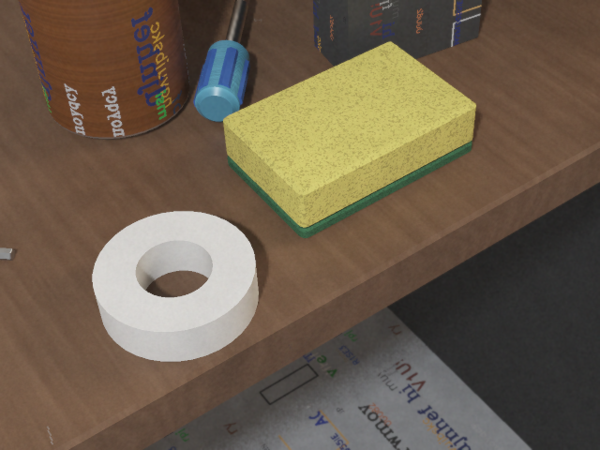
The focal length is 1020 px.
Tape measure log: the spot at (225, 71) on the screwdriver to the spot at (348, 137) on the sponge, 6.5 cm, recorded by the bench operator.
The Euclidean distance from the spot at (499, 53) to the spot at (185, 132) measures 13.5 cm.
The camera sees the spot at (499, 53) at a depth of 42.5 cm.
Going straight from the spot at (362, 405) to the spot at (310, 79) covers 70 cm.
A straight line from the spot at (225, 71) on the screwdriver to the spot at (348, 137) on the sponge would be 6.5 cm long.
